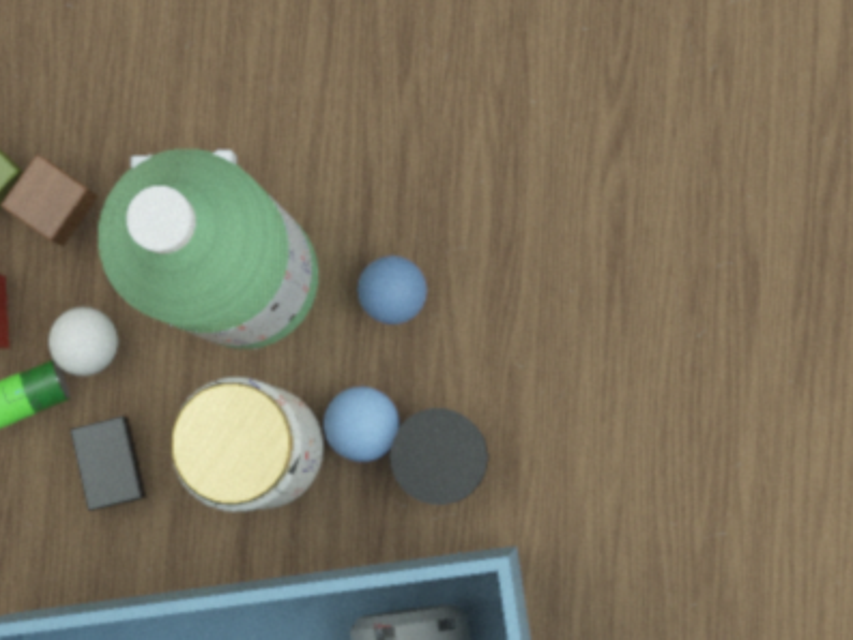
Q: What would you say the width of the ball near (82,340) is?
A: About 0.04 m.
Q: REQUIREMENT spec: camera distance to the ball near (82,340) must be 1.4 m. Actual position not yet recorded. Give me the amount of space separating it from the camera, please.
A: About 1.39 m.
